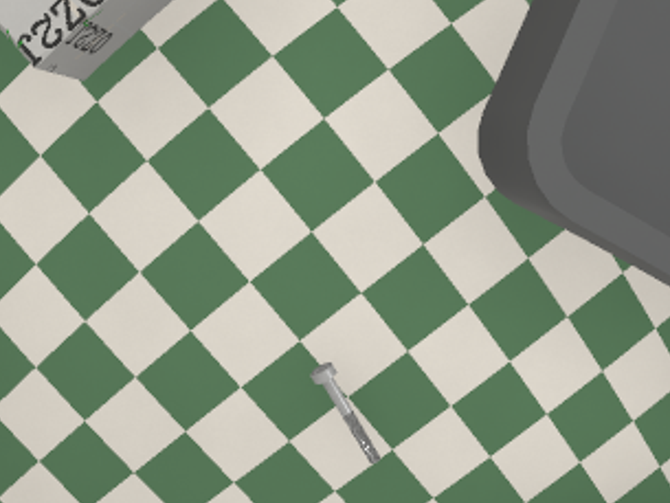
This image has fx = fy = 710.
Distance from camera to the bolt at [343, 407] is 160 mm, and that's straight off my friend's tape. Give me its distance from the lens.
160 mm

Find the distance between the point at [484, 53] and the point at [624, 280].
roughly 64 mm

